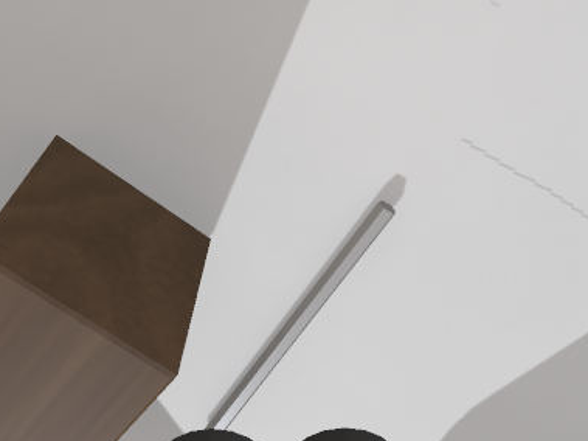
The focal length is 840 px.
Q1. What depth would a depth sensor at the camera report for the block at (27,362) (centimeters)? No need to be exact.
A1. about 12 centimetres

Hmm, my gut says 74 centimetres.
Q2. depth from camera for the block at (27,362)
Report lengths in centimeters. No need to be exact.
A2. about 12 centimetres

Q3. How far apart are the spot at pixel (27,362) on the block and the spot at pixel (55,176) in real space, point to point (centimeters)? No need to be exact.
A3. about 3 centimetres

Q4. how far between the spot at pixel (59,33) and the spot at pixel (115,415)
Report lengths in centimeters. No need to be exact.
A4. about 6 centimetres

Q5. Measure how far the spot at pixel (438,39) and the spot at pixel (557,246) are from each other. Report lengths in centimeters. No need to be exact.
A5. about 4 centimetres

